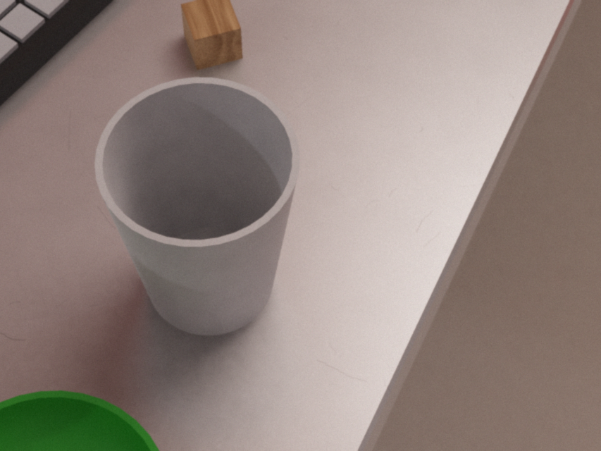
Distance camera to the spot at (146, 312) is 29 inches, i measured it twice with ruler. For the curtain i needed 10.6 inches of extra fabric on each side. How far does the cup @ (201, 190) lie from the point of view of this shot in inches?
28.9
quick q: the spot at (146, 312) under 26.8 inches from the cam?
no
